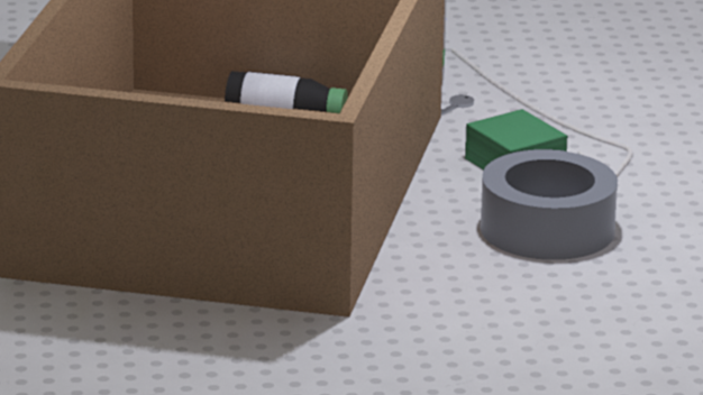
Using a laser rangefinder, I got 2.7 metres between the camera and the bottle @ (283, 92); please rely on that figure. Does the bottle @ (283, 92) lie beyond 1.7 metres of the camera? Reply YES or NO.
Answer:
YES
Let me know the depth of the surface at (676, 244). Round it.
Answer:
about 2.5 metres
